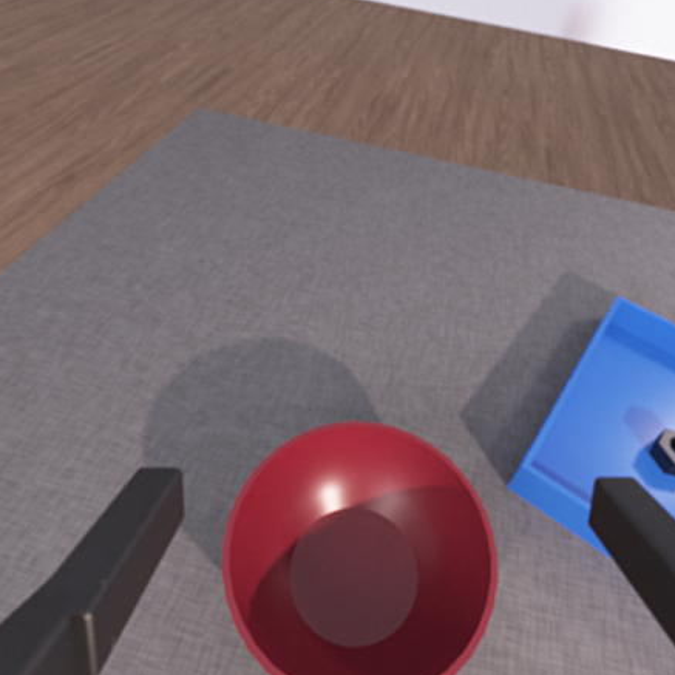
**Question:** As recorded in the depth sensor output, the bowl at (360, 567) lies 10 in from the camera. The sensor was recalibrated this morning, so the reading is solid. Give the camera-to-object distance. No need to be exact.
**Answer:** 10 in

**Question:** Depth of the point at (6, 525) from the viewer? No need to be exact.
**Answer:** 10 in

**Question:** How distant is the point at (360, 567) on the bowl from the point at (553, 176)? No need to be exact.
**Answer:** 90 in

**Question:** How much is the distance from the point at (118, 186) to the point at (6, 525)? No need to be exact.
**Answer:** 12 in

